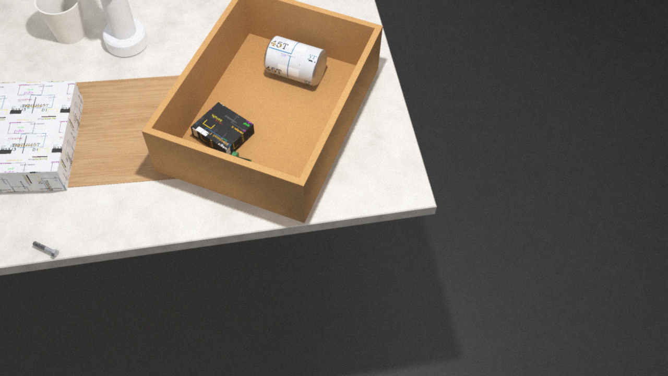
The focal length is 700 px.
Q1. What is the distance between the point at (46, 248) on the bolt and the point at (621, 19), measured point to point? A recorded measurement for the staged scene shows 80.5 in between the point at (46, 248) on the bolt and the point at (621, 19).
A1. 80.5 in

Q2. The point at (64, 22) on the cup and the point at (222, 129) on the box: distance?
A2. Approx. 16.3 in

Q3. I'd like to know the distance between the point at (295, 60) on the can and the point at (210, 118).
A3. Approx. 7.9 in

